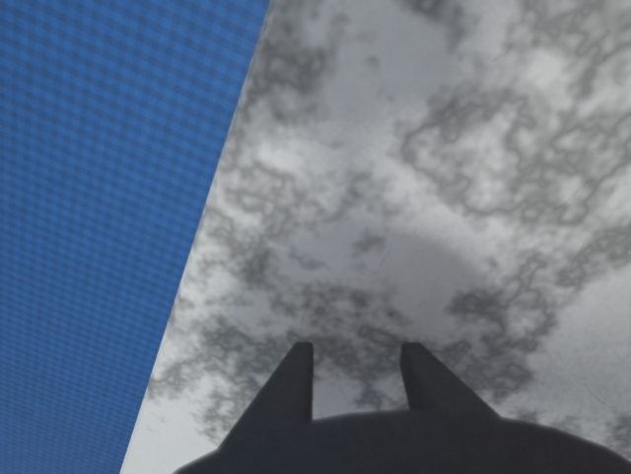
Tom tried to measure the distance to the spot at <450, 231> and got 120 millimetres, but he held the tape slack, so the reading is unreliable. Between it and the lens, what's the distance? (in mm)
84

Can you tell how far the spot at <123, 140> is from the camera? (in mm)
894

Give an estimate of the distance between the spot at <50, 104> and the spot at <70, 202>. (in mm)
265

